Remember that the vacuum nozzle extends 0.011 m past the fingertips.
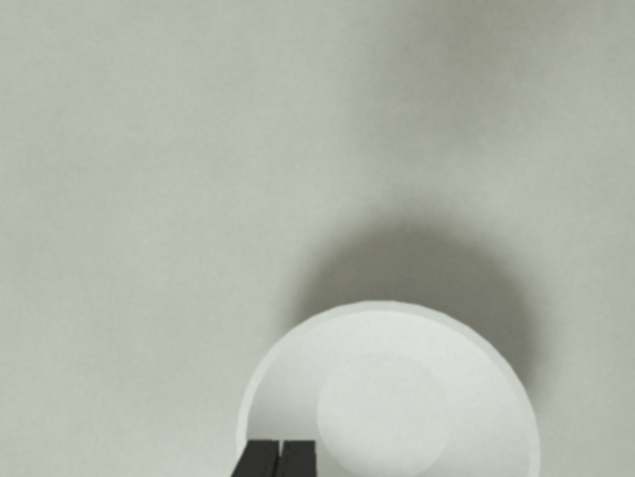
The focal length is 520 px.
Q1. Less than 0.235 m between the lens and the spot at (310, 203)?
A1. Yes.

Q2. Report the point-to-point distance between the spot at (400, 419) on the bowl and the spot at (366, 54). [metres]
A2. 0.13

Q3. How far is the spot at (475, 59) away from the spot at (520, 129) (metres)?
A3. 0.028

